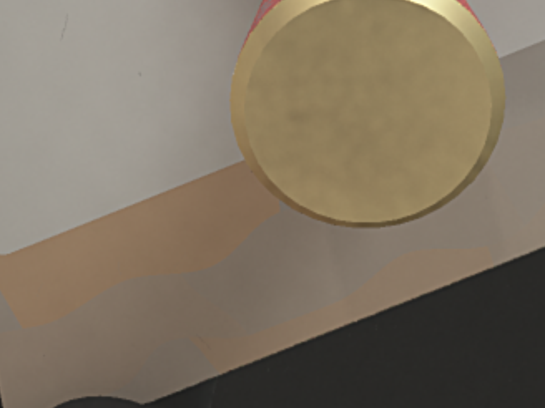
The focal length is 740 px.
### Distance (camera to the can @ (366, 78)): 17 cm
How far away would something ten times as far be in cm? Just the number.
170

